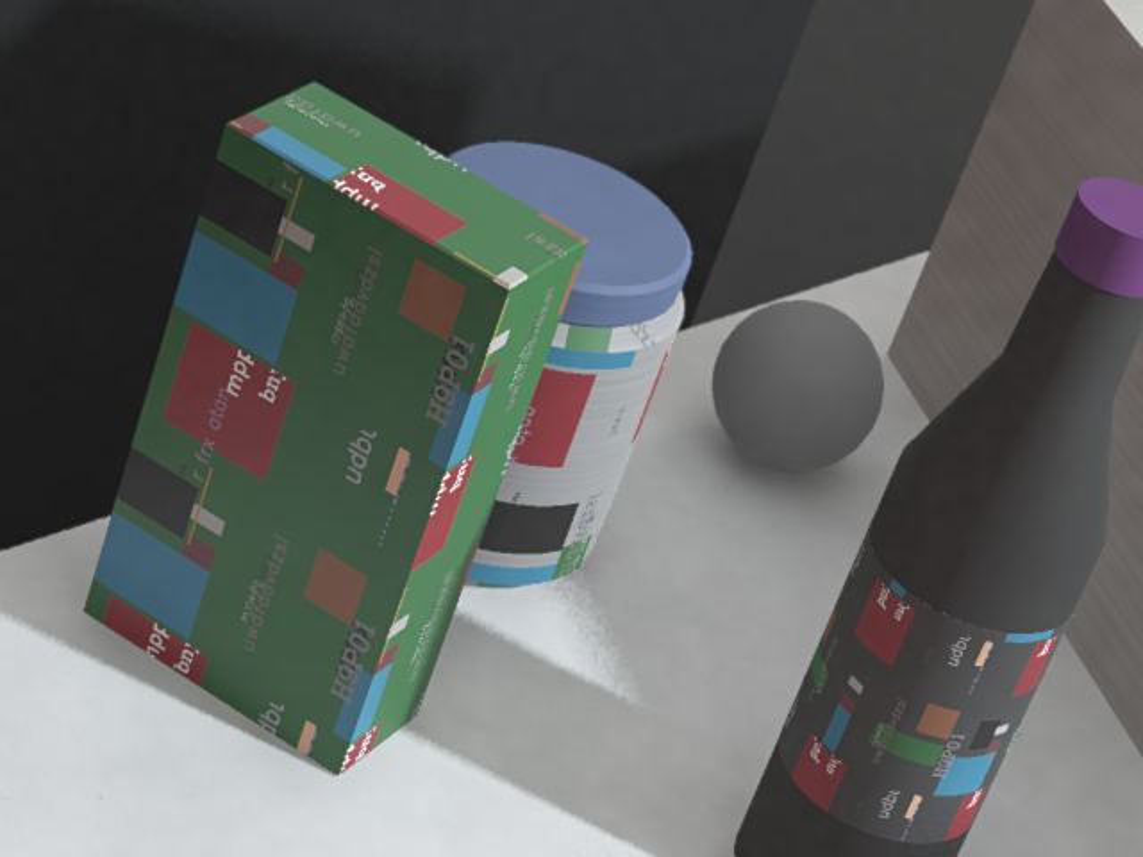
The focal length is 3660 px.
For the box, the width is 0.1 m.
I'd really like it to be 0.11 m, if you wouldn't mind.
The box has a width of 0.1 m.
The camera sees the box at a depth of 0.98 m.
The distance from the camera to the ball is 1.2 m.
